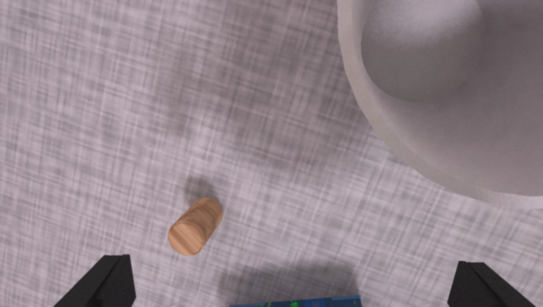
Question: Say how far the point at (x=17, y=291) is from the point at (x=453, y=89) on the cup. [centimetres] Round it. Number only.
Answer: 31

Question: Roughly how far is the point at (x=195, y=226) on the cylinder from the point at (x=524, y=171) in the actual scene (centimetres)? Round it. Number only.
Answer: 13

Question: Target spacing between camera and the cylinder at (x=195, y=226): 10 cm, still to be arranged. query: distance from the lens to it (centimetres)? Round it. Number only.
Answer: 17

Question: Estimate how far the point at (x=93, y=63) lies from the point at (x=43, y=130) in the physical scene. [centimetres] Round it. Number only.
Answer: 5

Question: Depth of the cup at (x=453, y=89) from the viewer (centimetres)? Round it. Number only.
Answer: 16

